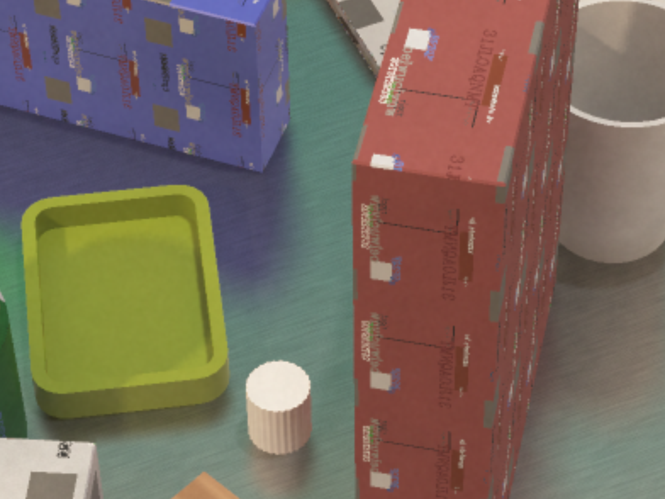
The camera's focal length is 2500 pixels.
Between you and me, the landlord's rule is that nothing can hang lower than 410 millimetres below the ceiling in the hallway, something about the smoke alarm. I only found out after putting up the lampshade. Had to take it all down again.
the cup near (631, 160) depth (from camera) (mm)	1078
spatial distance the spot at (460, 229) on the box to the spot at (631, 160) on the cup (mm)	265
